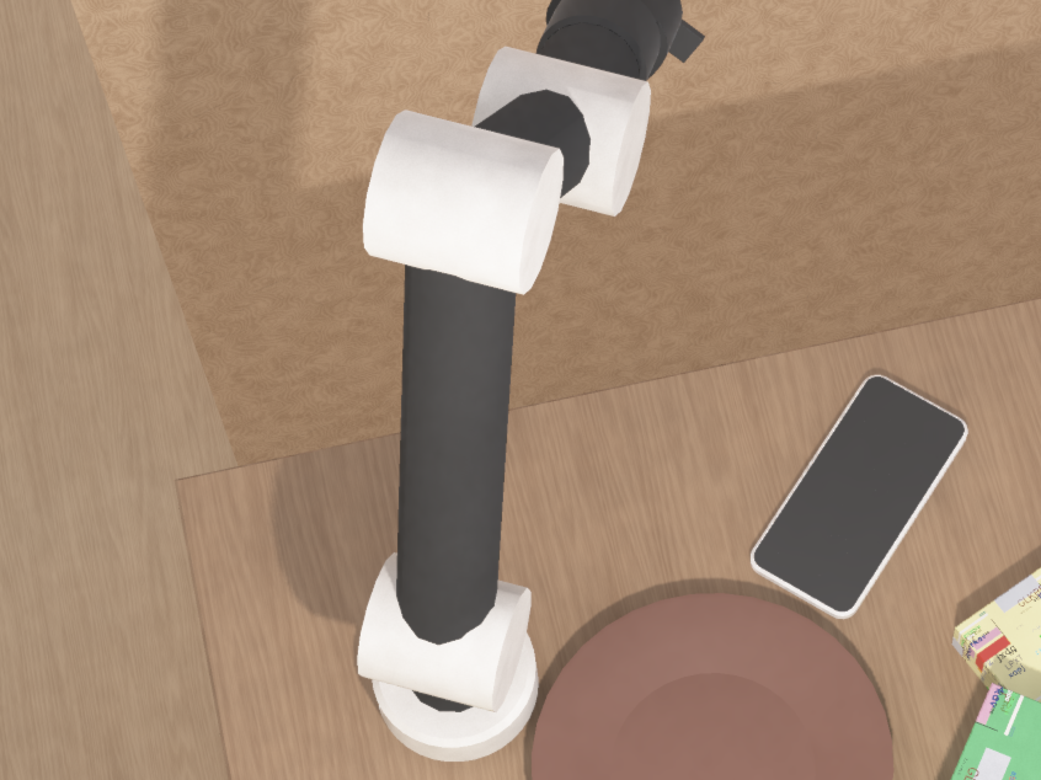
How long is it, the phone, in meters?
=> 0.15 meters
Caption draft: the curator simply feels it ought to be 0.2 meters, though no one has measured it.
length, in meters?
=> 0.15 meters
